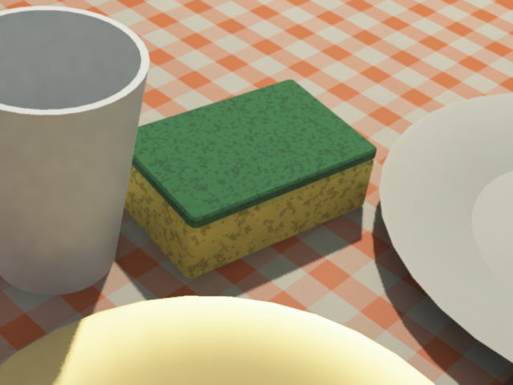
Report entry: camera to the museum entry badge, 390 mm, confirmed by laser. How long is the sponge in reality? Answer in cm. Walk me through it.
Depth ≈ 43.1 cm
Edge pixels: (132, 216), (348, 124)
Span in pixels = √((348 − 132)² + (216 − 124)²) = 235 px
Focal length ≈ 920 px
True span = depth × span in pixels ÷ focal length = 43.1 × 235 ÷ 920 = 11.0 cm
